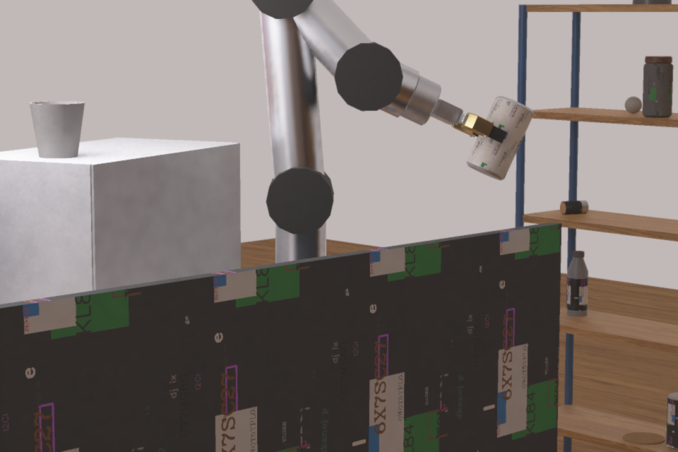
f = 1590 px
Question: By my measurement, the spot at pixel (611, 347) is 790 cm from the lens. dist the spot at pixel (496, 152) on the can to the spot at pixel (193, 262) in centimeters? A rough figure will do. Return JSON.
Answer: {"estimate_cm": 67}

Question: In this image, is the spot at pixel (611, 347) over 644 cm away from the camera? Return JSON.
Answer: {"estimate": true}

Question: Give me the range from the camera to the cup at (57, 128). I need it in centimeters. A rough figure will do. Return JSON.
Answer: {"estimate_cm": 308}

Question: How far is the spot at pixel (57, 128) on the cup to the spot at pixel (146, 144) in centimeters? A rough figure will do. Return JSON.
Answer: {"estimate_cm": 38}

